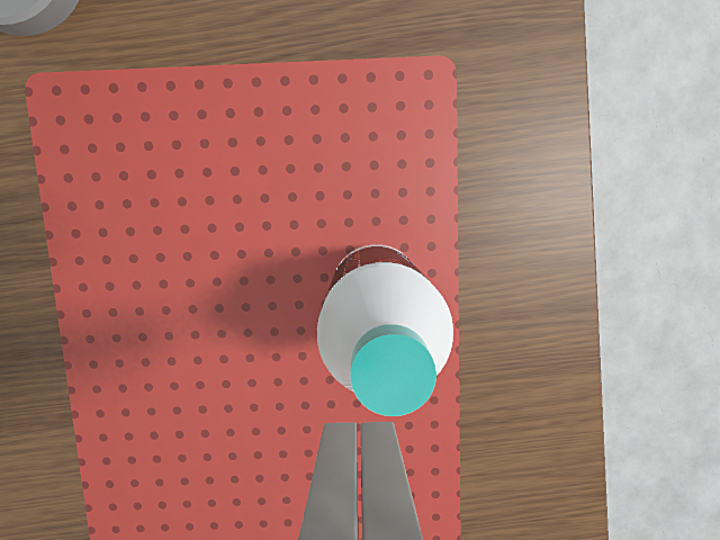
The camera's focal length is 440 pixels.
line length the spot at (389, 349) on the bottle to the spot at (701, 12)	110.6 centimetres
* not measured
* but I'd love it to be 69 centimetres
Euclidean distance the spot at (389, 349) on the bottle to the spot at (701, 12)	110.6 centimetres
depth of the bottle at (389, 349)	15.2 centimetres
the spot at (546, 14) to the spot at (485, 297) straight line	19.2 centimetres
